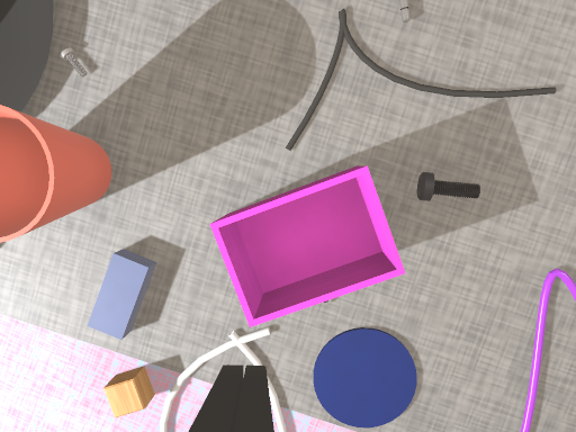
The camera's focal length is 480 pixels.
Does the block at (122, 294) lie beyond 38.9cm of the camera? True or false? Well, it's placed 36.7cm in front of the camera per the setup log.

False

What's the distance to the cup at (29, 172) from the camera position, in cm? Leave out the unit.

36.1

